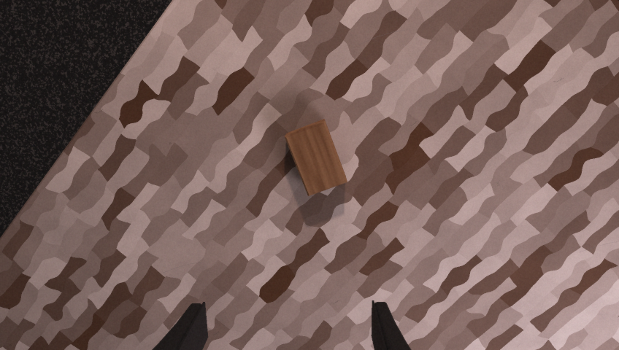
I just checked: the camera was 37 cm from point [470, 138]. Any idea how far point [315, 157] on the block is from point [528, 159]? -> 21.1 cm.
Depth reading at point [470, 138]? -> 37 cm.
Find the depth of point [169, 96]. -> 36.8 cm.
